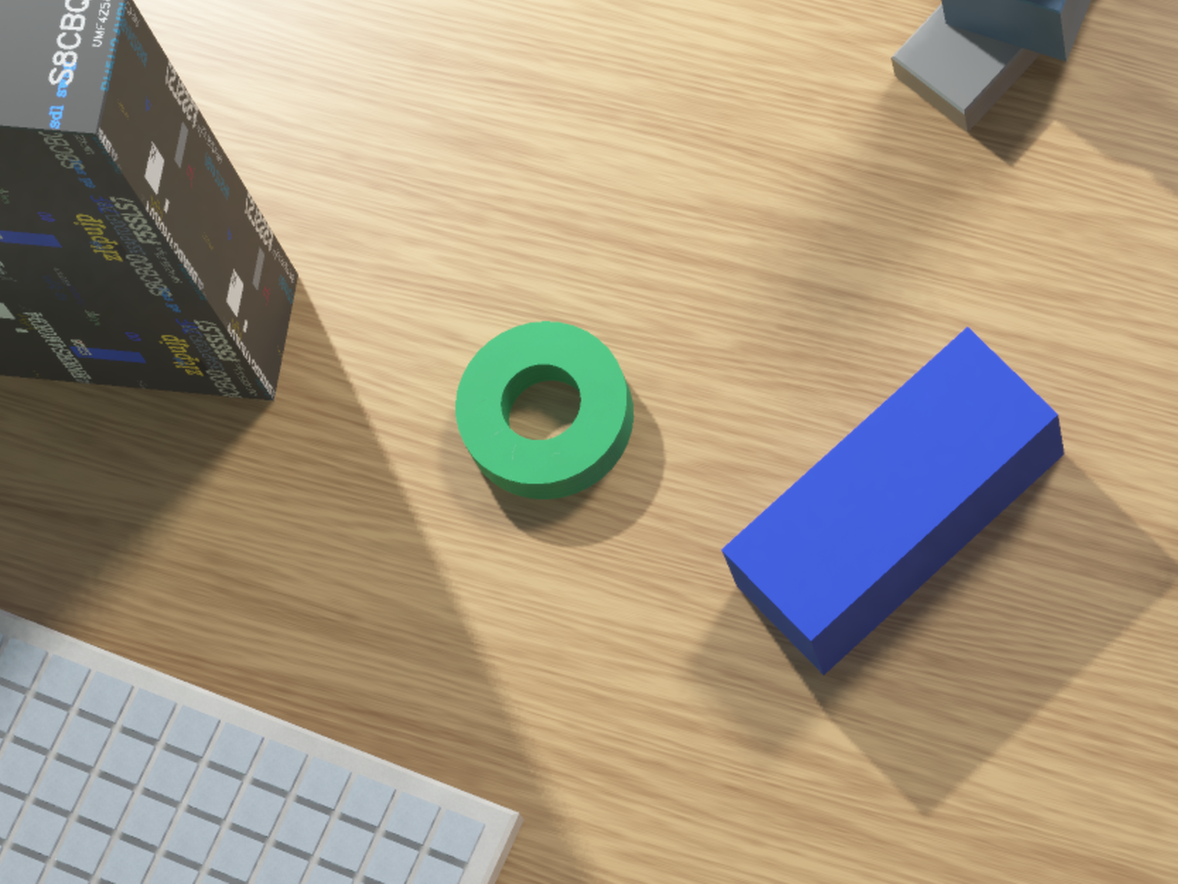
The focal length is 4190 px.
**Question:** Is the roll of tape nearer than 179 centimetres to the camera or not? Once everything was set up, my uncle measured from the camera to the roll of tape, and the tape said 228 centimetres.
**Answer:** no

